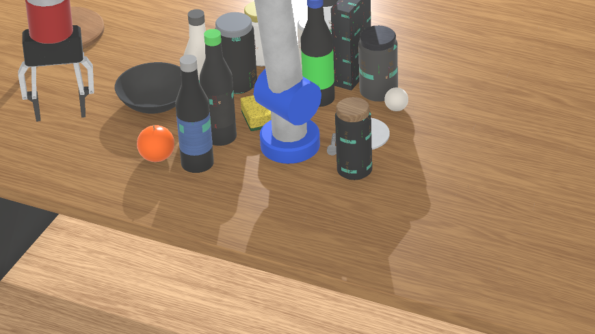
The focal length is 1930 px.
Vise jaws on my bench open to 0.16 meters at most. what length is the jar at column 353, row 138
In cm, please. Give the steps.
Distance ≈ 343.9 cm
Opposite edges: (352, 97), (354, 179)
Span in pixels = sqrt((354 - 352)^2 + (179 - 97)^2) = 82 px
Real span = distance * span in pixels / focal length = 343.9 * 82 / 1930 = 14.6 cm
